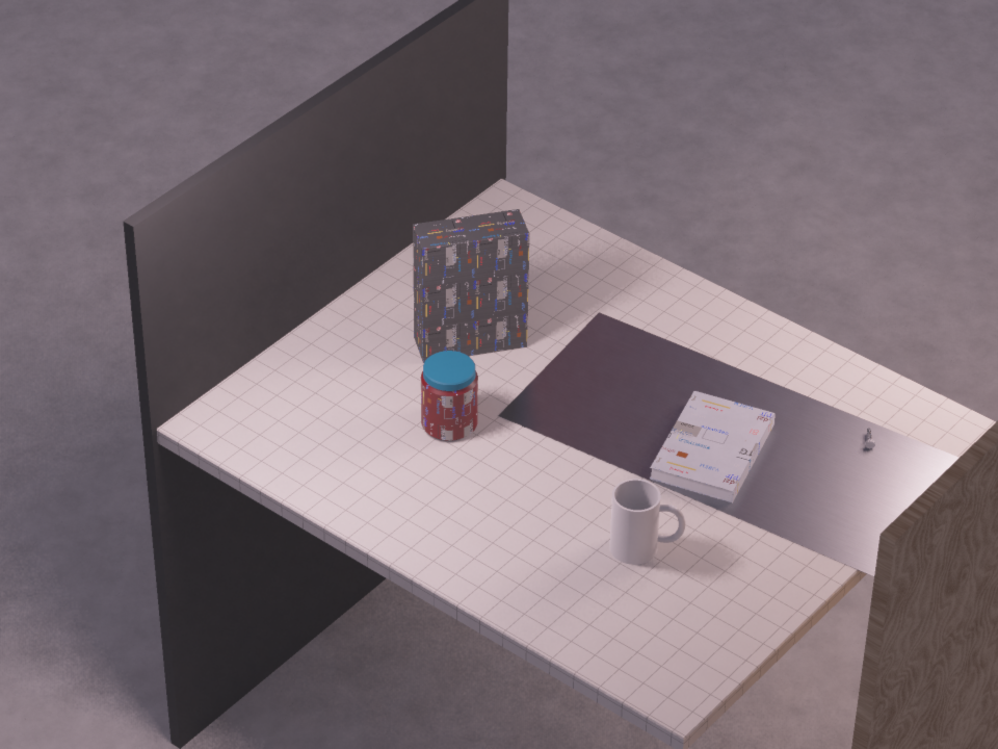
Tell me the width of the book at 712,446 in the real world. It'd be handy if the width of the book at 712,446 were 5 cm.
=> Probably around 13 cm.
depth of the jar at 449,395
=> Close to 411 cm.
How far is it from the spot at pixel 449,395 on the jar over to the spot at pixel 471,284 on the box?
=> They're about 20 cm apart.
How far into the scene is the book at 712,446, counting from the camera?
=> Roughly 413 cm from the viewpoint.
